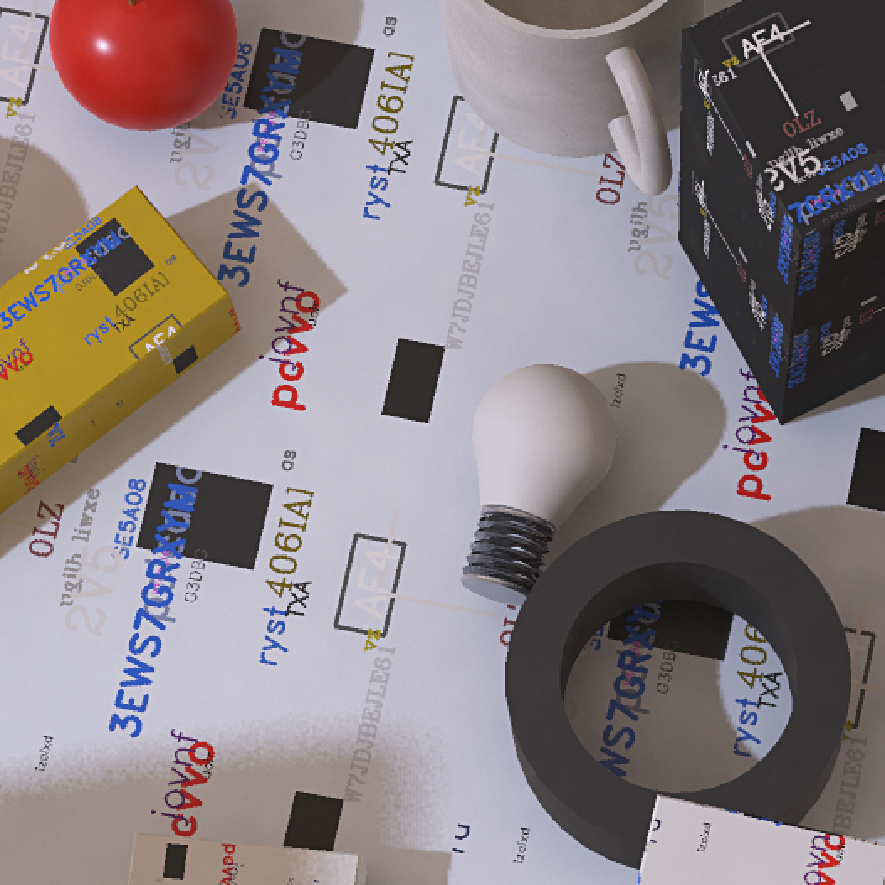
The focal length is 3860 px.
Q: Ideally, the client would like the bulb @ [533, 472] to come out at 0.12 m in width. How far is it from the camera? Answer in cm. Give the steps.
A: Physical span ≈ 3.7 cm
Endpoints: (478, 480), (592, 489)
Span in pixels = √((592 − 478)² + (489 − 480)²) = 114 px
Depth = focal length × physical span ÷ span in pixels = 3860 × 3.7 ÷ 114 = 125.3 cm
